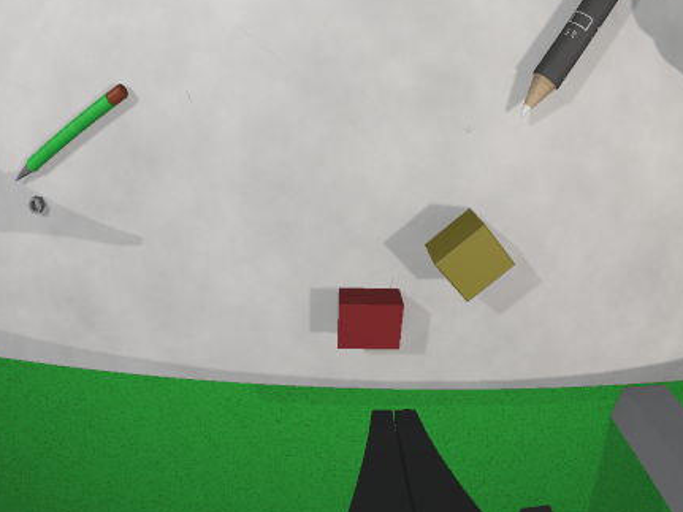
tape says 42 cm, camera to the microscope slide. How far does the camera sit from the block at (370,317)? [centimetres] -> 25
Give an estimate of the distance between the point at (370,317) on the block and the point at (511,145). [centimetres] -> 12
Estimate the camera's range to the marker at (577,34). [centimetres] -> 20
